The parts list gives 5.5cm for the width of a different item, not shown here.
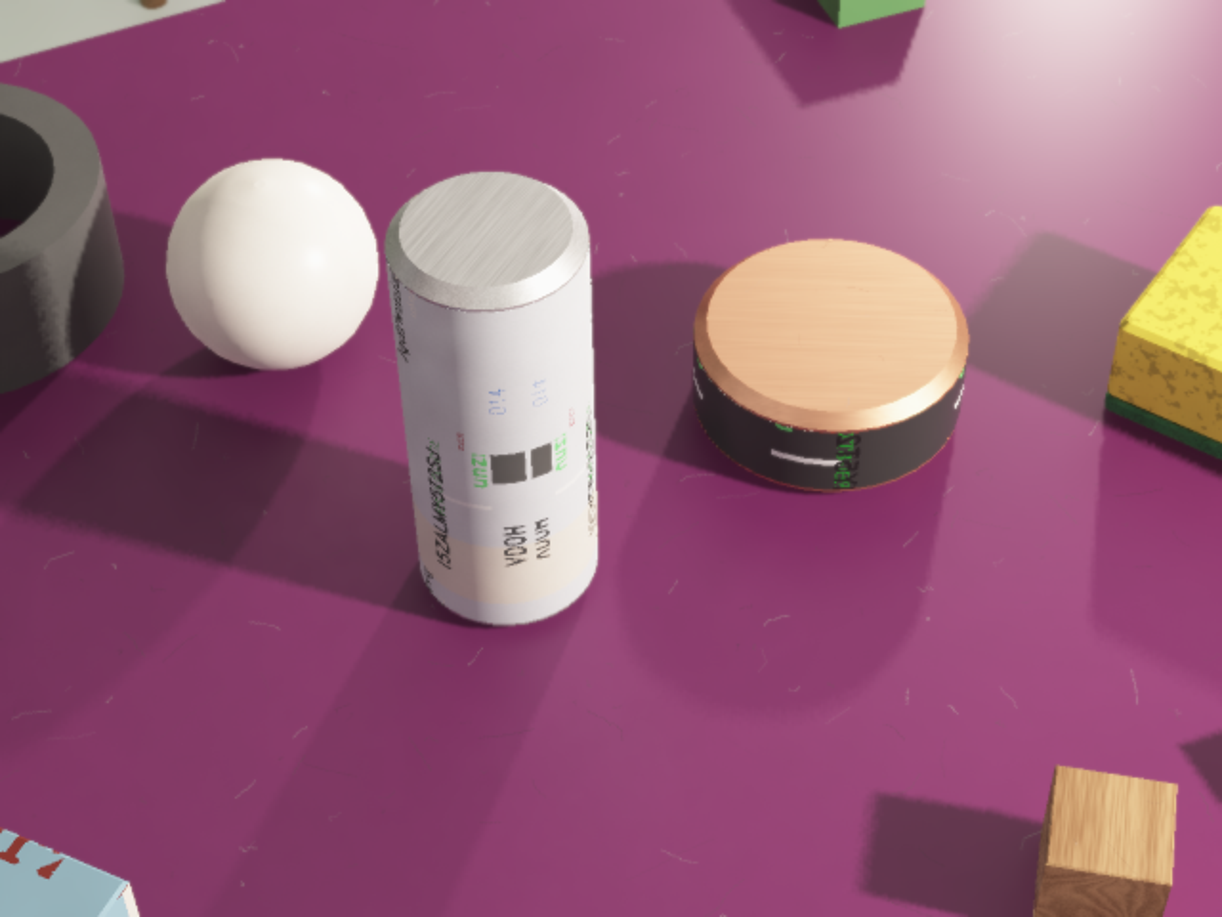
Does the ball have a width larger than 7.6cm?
No
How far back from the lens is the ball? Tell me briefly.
The z-distance from the camera to the ball is 71cm.
